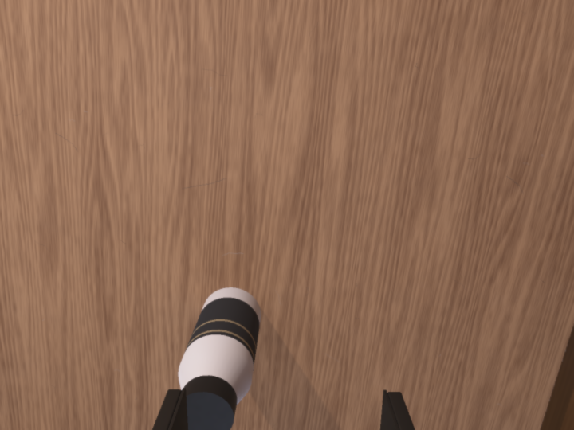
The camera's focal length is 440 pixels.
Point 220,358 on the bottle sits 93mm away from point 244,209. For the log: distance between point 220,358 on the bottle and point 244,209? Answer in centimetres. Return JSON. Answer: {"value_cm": 9.3}
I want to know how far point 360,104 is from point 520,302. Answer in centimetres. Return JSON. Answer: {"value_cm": 16.9}
